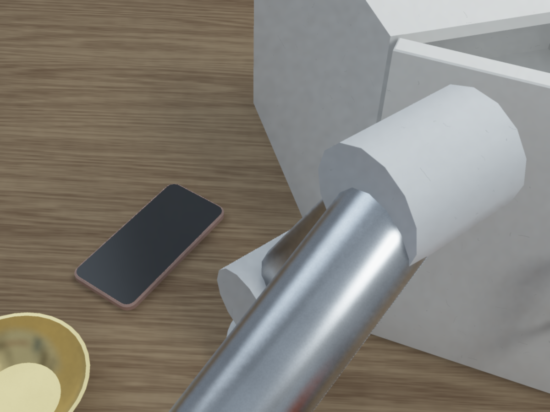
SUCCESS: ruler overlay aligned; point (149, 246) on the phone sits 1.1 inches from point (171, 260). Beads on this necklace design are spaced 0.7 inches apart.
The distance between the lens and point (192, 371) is 24.4 inches.
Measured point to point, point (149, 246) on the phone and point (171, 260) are 1.1 inches apart.
